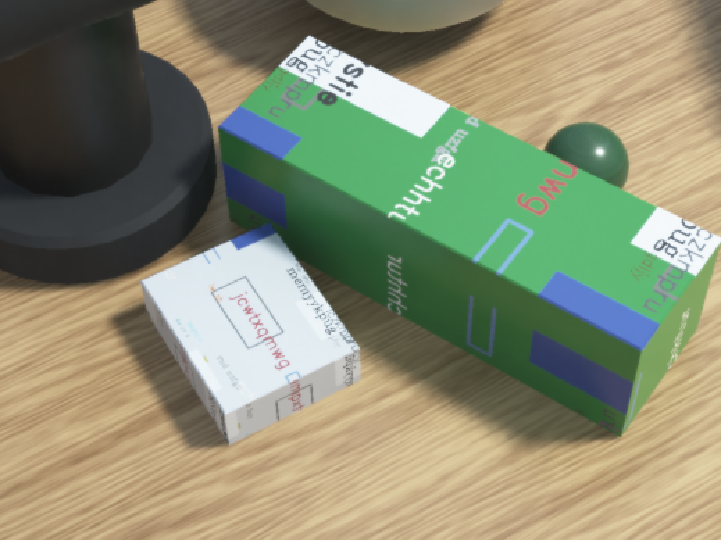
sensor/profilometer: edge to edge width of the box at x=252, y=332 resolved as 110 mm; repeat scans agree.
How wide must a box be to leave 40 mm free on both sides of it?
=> 190 mm
